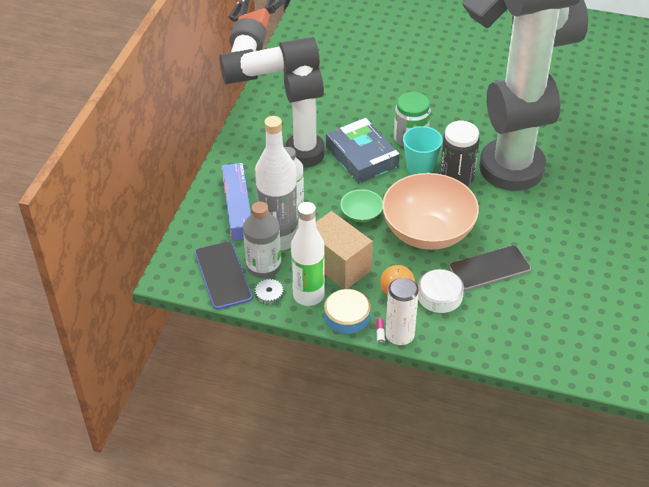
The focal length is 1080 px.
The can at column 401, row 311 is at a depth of 6.2 ft.
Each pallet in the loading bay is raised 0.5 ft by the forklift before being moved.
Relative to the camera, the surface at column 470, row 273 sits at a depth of 6.8 ft.
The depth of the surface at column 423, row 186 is 7.1 ft.
